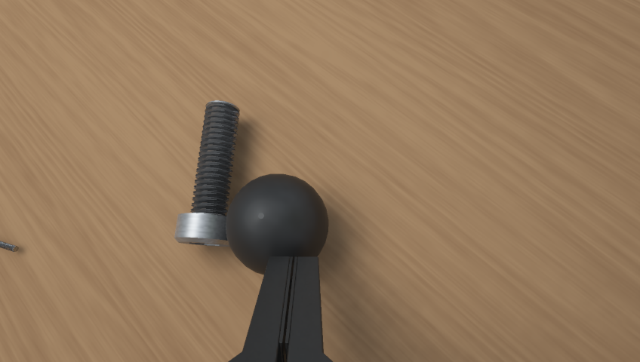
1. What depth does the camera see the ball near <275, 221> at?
About 12.1 centimetres from the camera.
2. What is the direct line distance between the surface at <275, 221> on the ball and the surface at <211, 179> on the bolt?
Around 4.6 centimetres, point to point.
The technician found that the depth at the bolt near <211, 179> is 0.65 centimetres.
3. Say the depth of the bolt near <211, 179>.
That 0.65 centimetres doesn't fit this picture. I'd estimate 15.1 centimetres.
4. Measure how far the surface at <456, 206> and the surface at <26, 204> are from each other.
It's about 21.5 centimetres.
